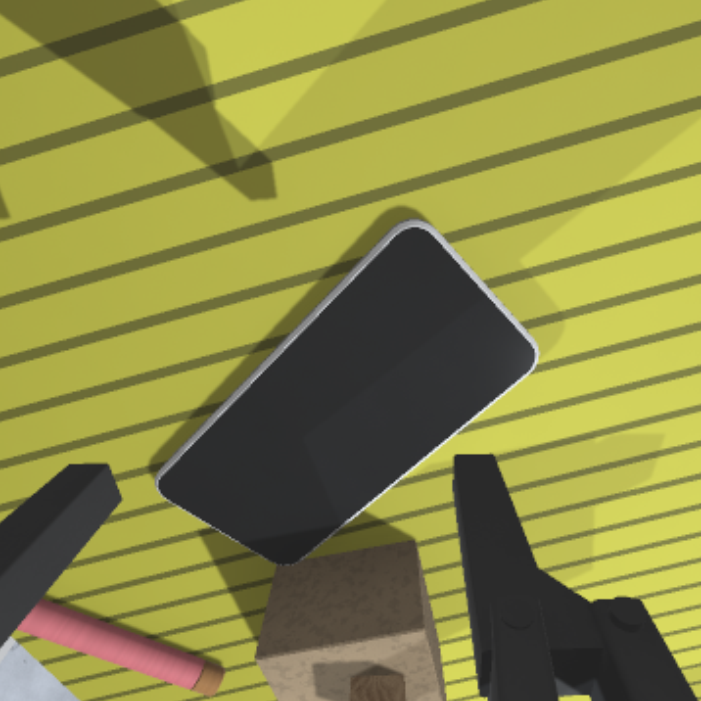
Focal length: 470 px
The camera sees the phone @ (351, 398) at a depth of 7 inches.
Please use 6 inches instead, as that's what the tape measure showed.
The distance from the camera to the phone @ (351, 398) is 6 inches.
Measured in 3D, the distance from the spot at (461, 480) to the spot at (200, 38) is 5 inches.
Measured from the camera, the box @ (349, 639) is 6 inches away.
